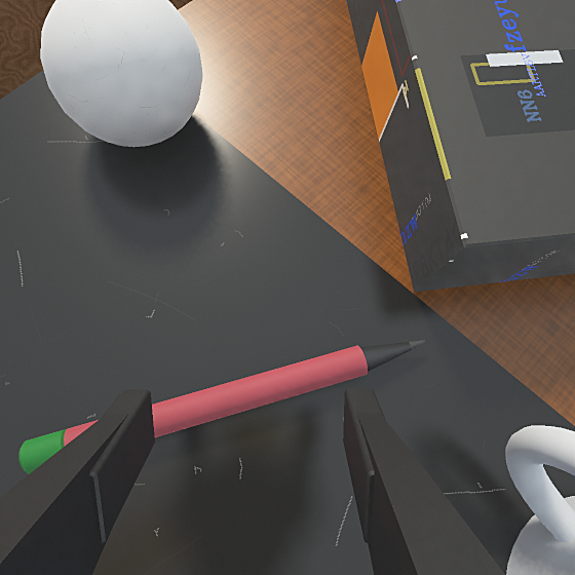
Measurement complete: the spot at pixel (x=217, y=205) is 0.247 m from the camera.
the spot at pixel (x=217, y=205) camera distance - 0.247 m
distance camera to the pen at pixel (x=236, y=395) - 0.201 m
